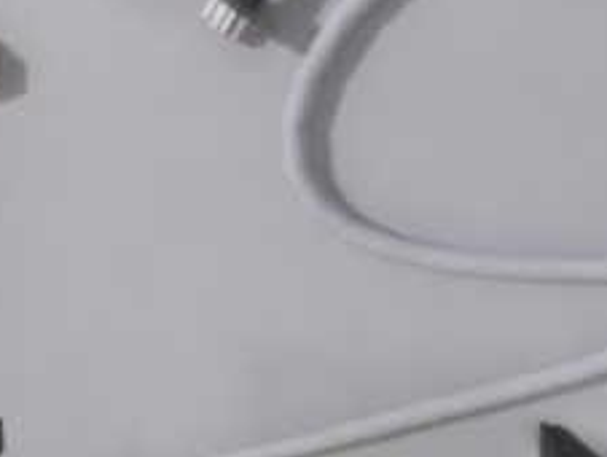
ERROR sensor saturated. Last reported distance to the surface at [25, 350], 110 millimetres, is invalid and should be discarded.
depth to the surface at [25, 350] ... 232 millimetres
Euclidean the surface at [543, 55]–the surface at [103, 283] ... 121 millimetres
